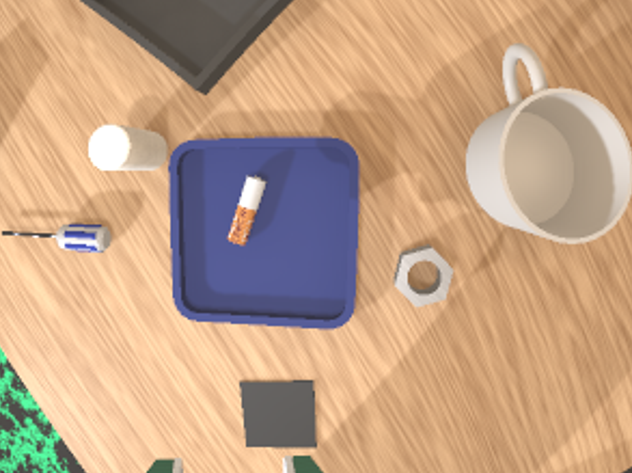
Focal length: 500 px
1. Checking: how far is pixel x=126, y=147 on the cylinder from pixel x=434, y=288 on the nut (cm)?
approx. 23.5 cm
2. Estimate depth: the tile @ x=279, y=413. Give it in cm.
approx. 39.2 cm
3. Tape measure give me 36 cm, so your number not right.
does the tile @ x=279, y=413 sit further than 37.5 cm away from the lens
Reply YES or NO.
NO
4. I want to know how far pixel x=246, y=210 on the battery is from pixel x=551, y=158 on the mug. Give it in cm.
approx. 21.3 cm
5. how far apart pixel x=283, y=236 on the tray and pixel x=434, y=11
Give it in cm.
approx. 19.2 cm
